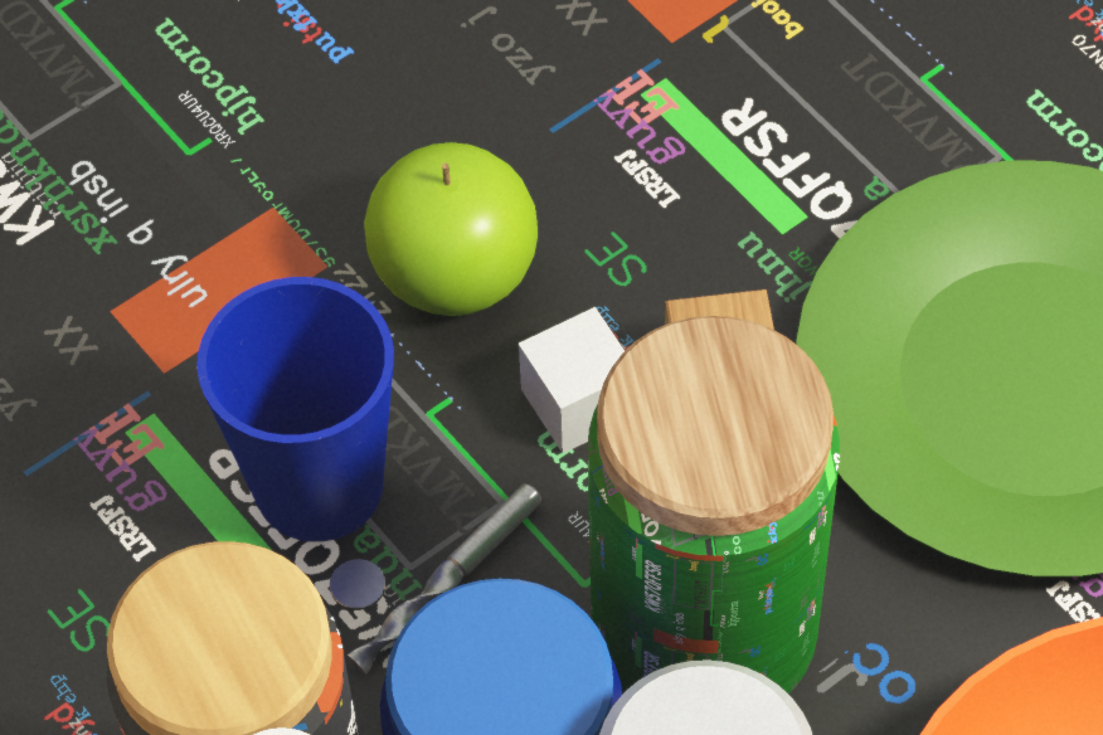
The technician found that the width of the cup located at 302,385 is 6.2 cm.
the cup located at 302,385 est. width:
6.2 cm.
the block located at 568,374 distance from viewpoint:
105.6 cm.
